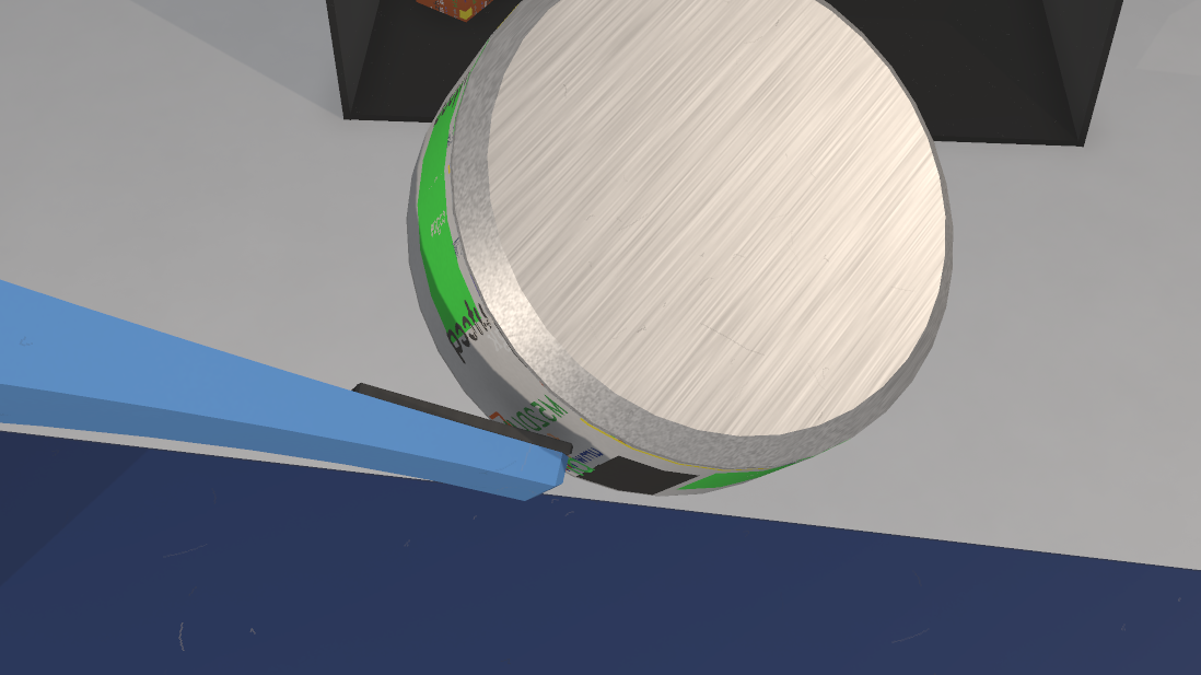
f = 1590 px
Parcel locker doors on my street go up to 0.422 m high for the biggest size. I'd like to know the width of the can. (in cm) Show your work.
Depth ≈ 24.1 cm
Opposite edges: (462, 73), (908, 385)
Apparent size = √((908 − 462)² + (385 − 73)²) = 544 px
True size = depth × apparent size / focal length = 24.1 × 544 / 1590 = 8.2 cm
